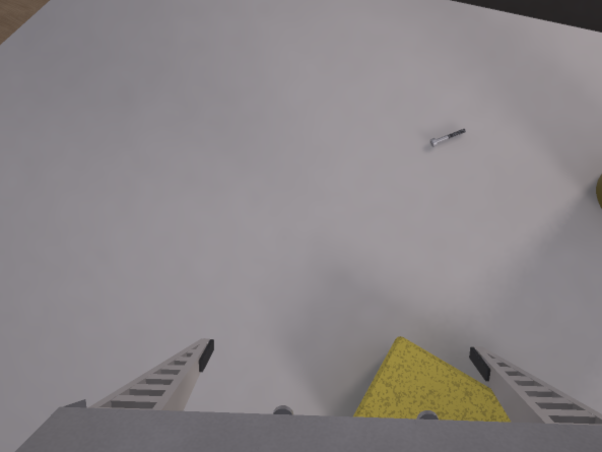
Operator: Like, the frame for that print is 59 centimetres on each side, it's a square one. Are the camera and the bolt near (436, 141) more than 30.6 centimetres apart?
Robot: nope
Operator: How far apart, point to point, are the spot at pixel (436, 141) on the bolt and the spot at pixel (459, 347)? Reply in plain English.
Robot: It comes to 12.8 centimetres.
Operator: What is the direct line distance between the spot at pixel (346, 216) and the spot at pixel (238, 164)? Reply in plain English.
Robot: Approximately 8.9 centimetres.
